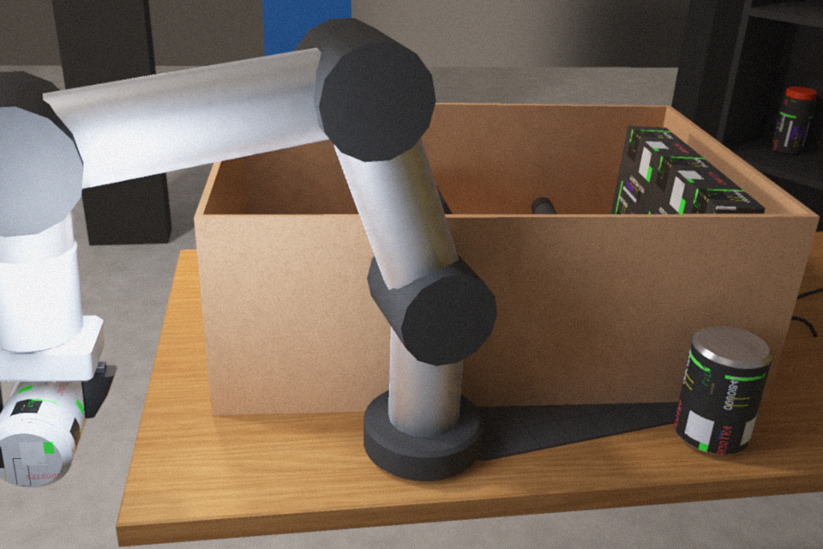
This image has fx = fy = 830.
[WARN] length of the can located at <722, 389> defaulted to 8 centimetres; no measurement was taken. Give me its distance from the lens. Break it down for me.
Physical size ≈ 12.6 cm
Endpoints: (706, 453), (737, 328)
Size in pixels = √((737 − 706)² + (453 − 328)²) = 129 px
Depth = focal length × physical size / size in pixels = 830 × 12.6 / 129 = 81.1 cm
